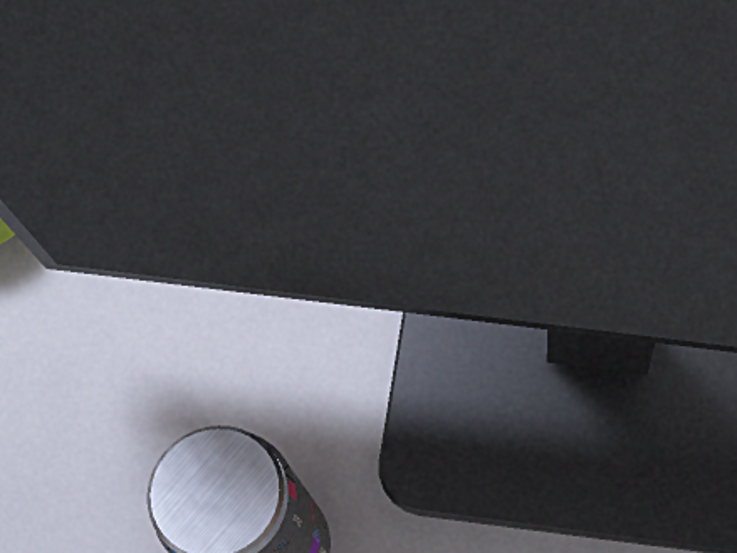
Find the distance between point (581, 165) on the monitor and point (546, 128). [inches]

1.2

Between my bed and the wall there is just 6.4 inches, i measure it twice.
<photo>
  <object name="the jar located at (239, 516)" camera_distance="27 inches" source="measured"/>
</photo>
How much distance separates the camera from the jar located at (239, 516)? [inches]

27

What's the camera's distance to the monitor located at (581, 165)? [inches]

21.8

